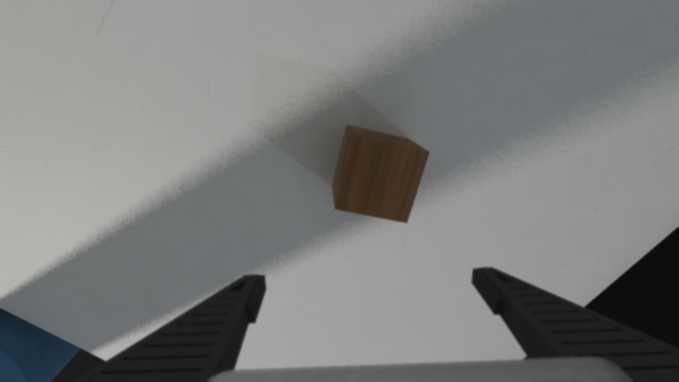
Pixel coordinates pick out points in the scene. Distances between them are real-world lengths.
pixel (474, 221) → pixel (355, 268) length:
0.086 m
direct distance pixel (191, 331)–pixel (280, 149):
0.135 m
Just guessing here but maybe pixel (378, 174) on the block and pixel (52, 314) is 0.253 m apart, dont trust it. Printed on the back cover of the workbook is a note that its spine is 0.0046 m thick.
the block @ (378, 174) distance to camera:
0.168 m
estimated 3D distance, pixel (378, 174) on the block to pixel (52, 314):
0.239 m
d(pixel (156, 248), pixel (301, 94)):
0.135 m
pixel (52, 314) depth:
0.226 m
